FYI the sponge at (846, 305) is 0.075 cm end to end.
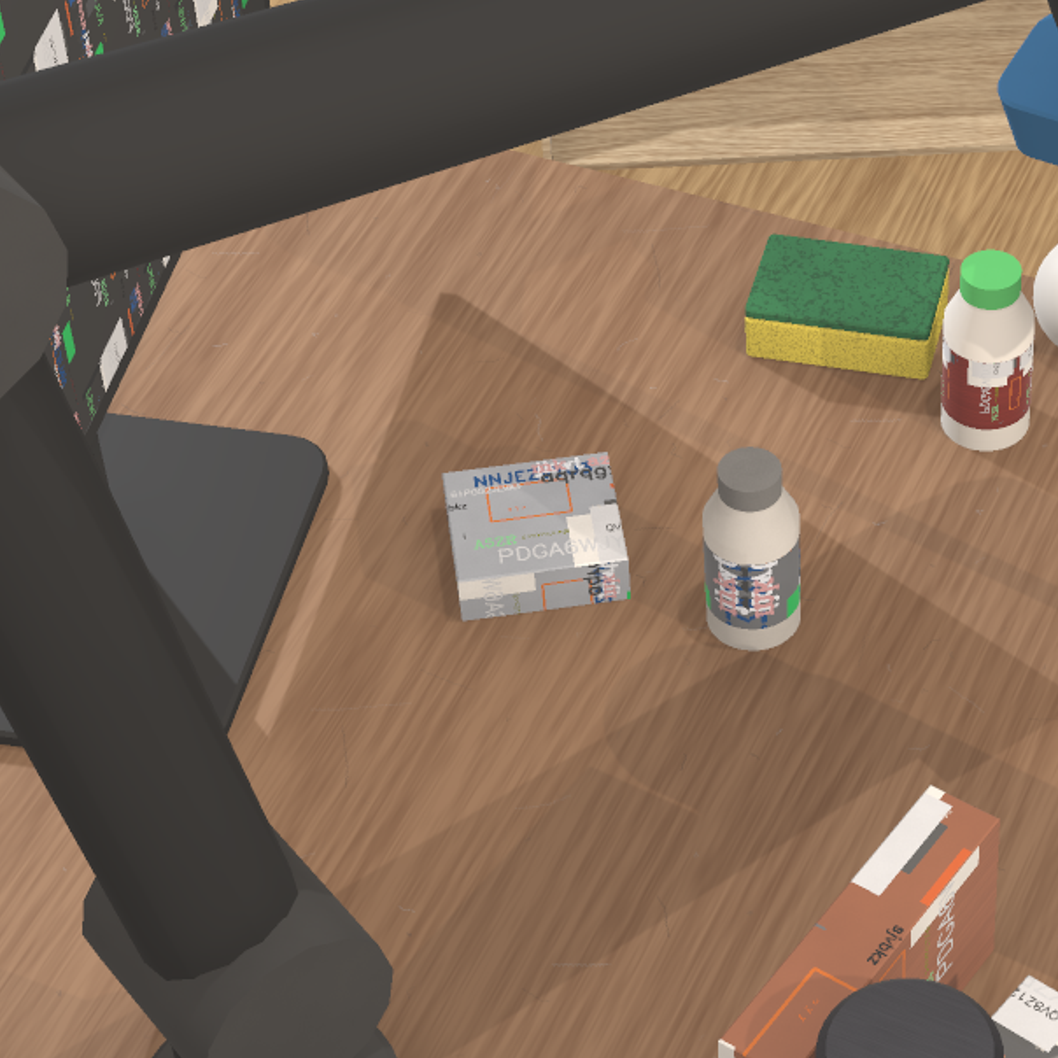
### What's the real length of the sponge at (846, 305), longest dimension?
Roughly 10 cm. The 0.075 cm figure must have the wrong number or unit.

